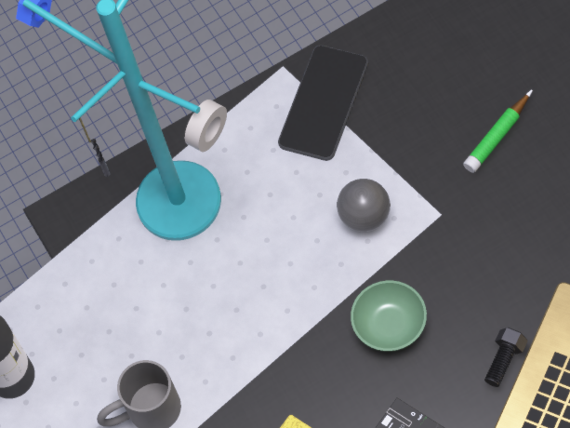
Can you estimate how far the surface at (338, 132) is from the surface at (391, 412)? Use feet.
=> 1.4
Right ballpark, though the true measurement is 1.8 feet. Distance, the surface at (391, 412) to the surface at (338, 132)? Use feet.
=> 1.8
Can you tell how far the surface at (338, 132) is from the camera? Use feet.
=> 11.6
